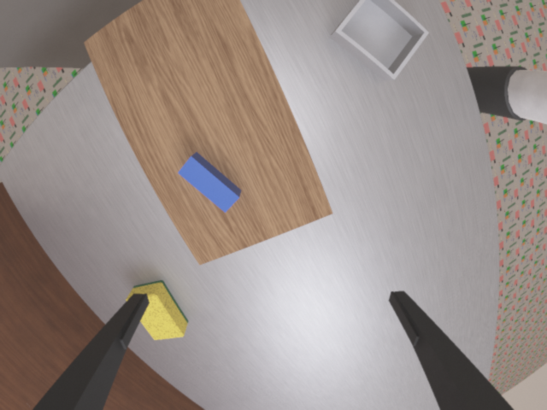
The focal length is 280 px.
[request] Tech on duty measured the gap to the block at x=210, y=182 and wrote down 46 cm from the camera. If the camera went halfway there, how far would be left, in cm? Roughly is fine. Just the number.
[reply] 23
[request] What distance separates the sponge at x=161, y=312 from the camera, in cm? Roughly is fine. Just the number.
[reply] 55
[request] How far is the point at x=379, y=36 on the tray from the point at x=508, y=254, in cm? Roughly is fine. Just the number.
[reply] 264
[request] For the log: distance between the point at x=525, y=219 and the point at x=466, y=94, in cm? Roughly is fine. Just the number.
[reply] 236
